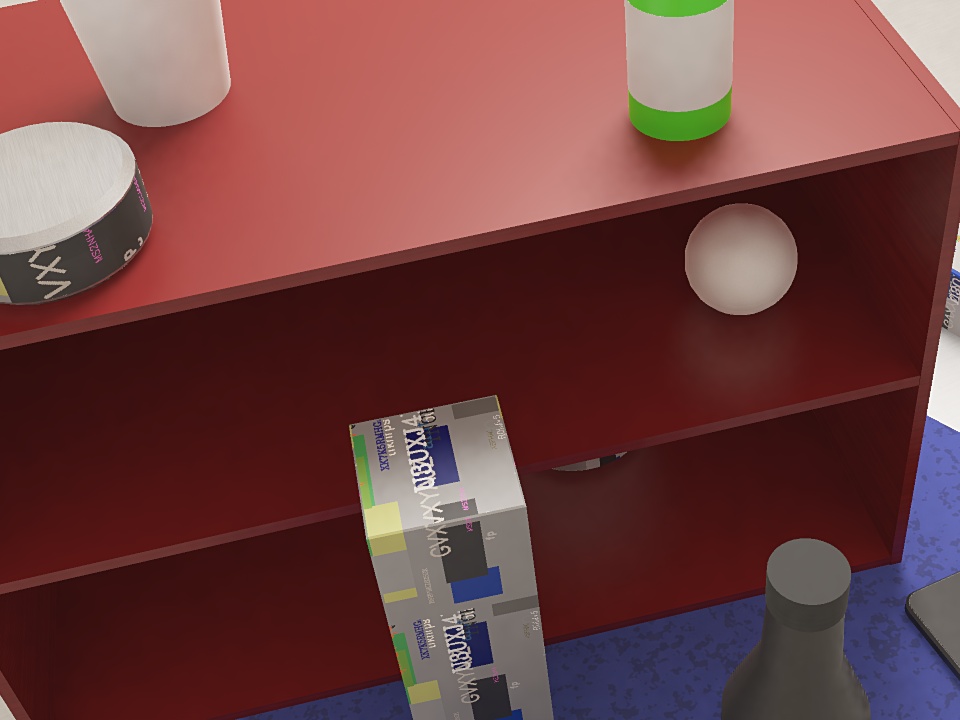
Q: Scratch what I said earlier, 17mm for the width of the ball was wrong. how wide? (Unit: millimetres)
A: About 55mm.
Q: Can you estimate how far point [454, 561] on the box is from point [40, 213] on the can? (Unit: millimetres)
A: About 220mm.
